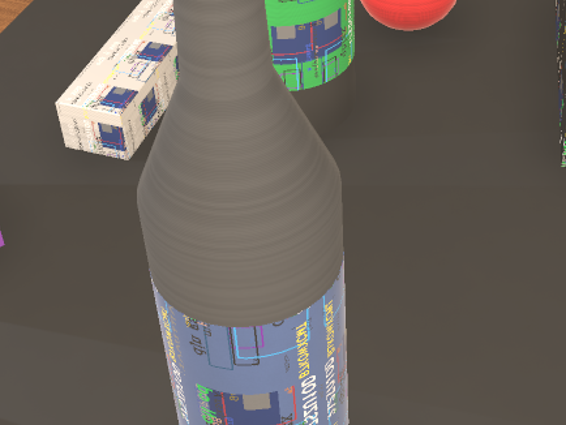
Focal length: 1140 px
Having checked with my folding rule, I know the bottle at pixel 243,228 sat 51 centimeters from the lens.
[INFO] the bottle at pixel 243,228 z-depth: 51 centimeters
